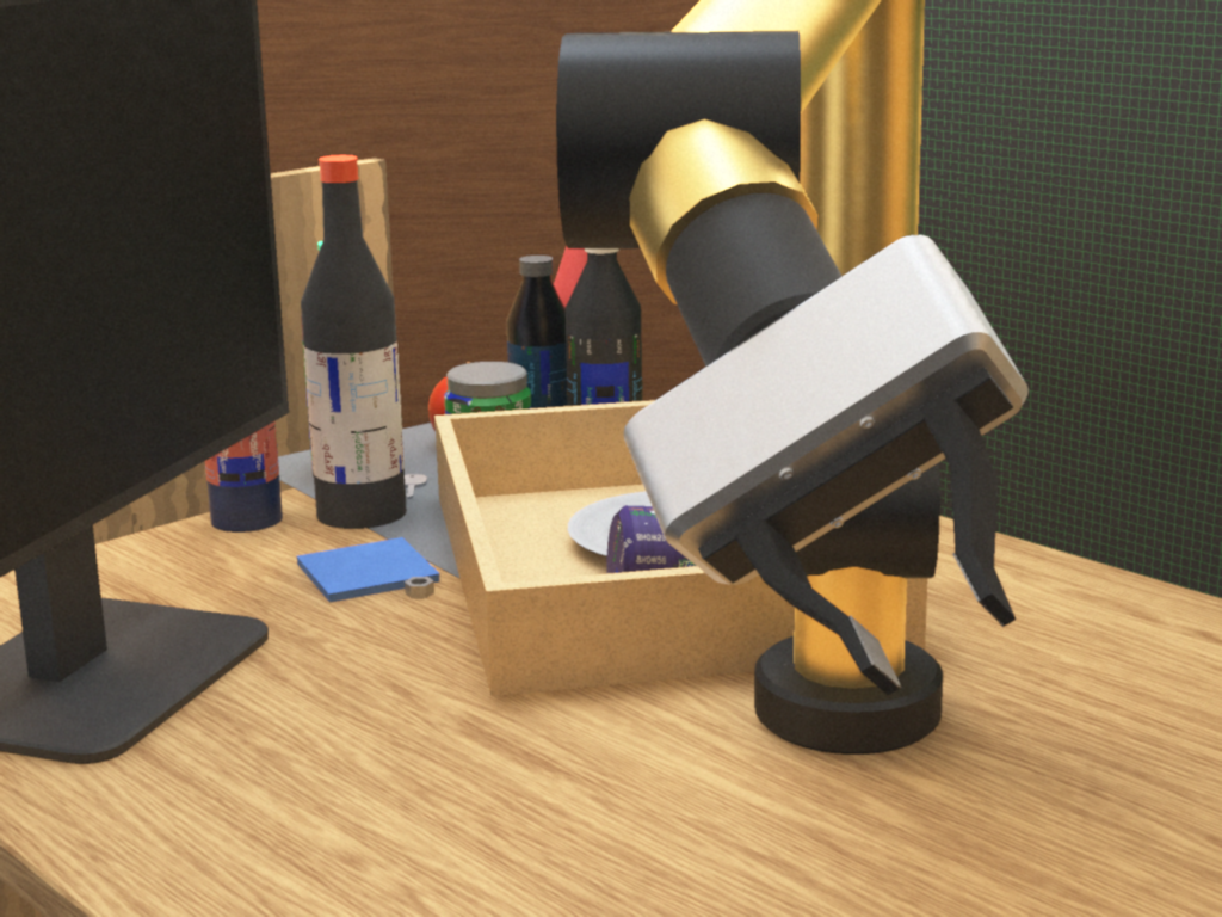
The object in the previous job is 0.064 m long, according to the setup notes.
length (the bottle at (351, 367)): 0.31 m
